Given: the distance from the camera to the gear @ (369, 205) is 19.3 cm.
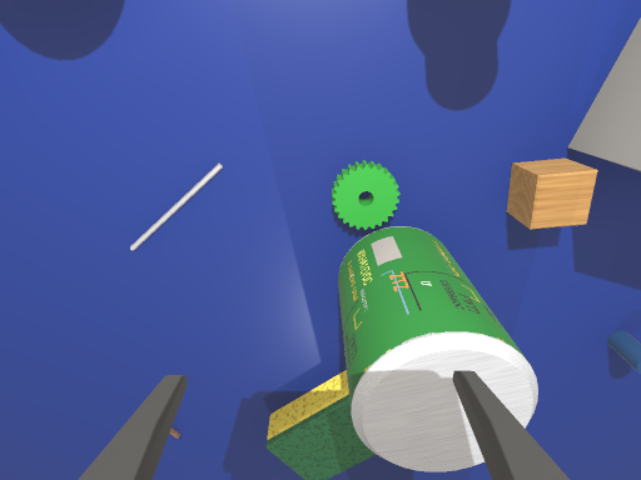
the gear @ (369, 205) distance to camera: 19.3 cm
